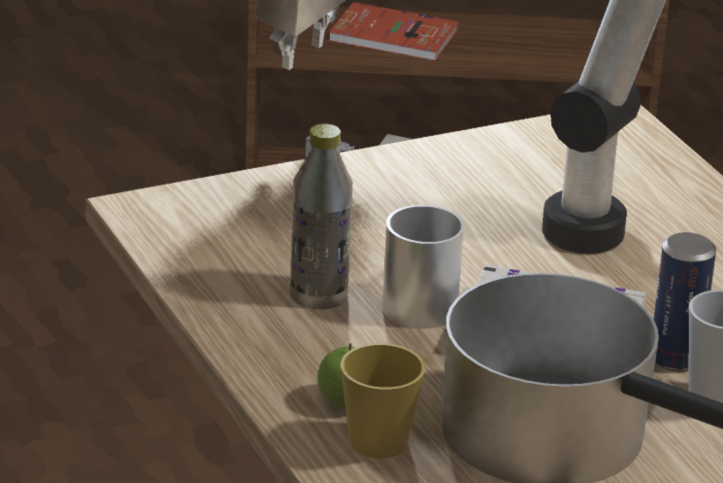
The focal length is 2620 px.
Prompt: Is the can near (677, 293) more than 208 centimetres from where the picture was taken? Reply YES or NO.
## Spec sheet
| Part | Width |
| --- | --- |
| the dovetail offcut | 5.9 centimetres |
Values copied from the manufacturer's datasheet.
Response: YES

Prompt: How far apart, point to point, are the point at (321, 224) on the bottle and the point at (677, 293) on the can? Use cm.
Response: 36

